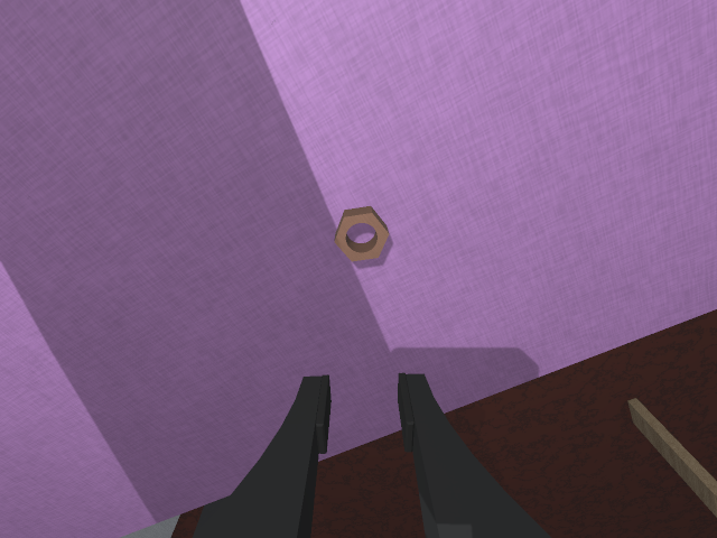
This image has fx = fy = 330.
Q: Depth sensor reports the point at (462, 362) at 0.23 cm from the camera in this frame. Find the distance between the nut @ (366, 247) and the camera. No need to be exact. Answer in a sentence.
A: I'd say 0.19 m.
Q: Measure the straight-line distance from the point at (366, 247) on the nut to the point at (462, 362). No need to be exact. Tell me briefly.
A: Approximately 0.11 m.
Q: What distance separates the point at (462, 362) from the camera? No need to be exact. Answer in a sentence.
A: I think there's been a mix-up: it looks like 0.23 m, not 0.23 cm.
